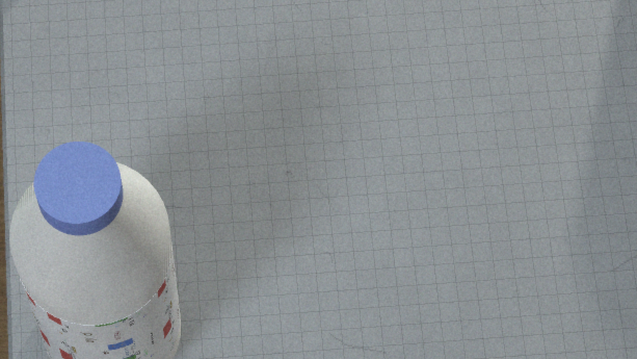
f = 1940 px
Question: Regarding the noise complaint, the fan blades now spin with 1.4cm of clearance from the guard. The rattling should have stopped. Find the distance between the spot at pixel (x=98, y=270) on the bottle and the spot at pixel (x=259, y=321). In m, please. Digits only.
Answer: 0.16

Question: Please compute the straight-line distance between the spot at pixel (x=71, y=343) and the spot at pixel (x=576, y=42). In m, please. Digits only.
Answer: 0.282

